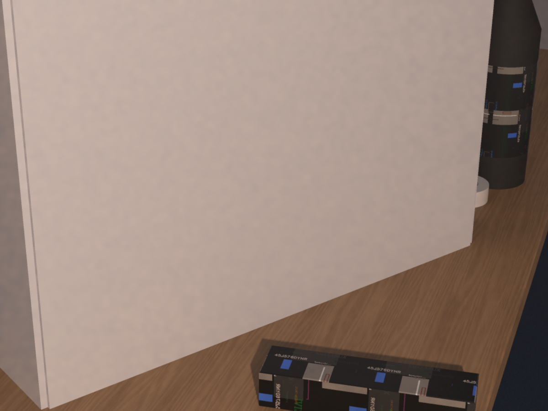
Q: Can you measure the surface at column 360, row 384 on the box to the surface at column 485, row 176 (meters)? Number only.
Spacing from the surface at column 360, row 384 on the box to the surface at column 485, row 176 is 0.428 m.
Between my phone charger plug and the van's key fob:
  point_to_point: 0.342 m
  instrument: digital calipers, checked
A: 0.428
